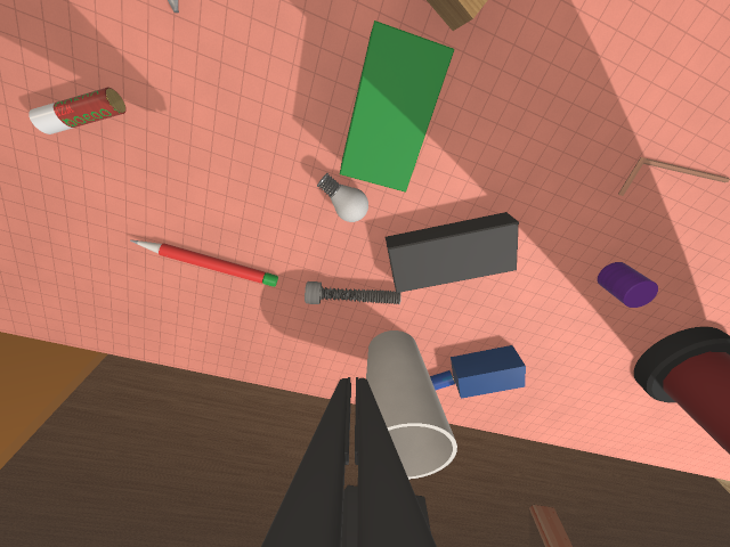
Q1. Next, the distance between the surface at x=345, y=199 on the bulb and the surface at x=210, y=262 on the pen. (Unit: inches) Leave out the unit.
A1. 4.6

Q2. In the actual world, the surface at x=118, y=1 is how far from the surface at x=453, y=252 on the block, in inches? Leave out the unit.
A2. 9.6

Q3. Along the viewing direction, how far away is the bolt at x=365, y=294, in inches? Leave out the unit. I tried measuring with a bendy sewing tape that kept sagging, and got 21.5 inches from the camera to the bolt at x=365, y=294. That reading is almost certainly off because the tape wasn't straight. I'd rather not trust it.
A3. 10.1

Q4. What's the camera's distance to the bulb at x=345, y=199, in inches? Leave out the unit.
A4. 8.1

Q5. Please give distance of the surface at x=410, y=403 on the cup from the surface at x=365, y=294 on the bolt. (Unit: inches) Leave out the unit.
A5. 3.5

